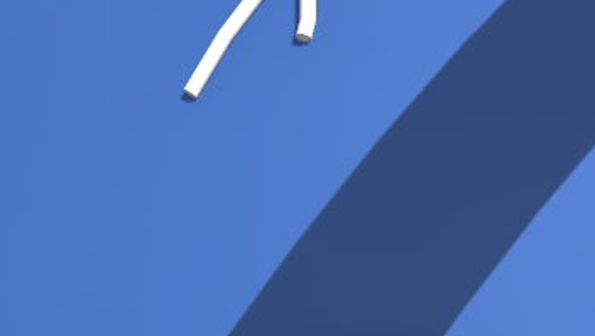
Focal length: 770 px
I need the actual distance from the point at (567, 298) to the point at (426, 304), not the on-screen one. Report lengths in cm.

approx. 4.6 cm

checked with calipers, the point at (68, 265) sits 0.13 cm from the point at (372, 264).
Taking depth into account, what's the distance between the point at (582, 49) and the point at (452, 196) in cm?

approx. 6.9 cm

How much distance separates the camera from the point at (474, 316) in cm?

approx. 26.6 cm

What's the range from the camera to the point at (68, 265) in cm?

approx. 30.8 cm

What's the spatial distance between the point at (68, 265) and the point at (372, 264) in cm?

Roughly 12.5 cm. The 0.13 cm figure must have the wrong number or unit.

